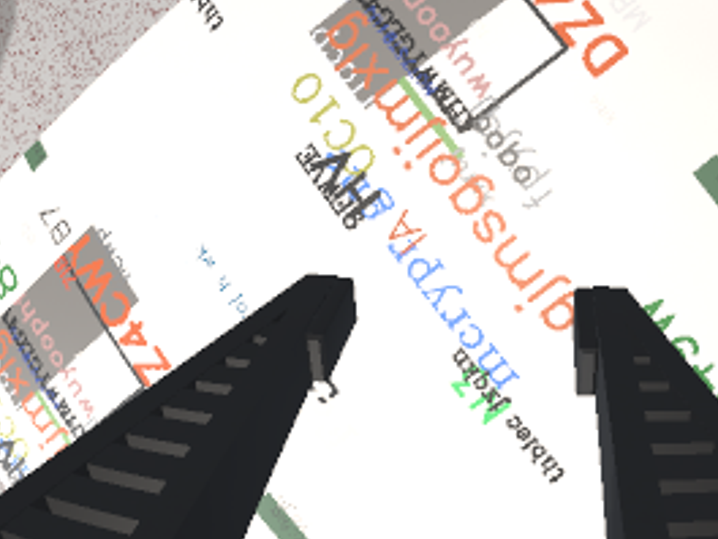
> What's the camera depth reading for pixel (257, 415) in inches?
2.9 in, roughly.
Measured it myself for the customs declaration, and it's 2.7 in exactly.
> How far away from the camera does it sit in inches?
No need to estimate: it's 2.7 in.
